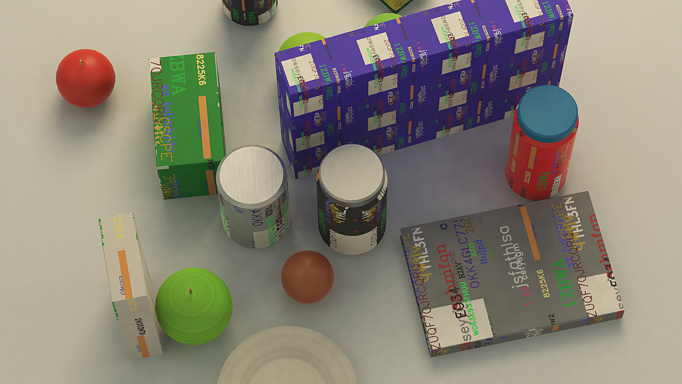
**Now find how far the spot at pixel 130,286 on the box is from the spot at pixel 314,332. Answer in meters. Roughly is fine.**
about 0.2m

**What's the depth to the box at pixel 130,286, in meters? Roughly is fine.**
about 1.8m

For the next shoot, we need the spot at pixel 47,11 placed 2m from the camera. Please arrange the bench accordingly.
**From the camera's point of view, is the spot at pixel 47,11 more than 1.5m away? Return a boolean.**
true

